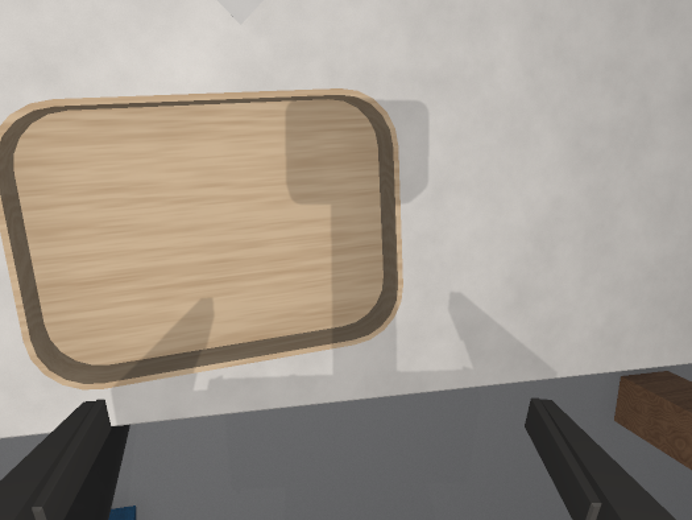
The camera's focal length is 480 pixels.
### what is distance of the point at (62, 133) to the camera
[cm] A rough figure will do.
34 centimetres

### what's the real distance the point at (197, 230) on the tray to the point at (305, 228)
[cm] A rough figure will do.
9 centimetres

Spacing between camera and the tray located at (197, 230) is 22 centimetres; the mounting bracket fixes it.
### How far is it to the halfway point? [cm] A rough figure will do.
11 centimetres

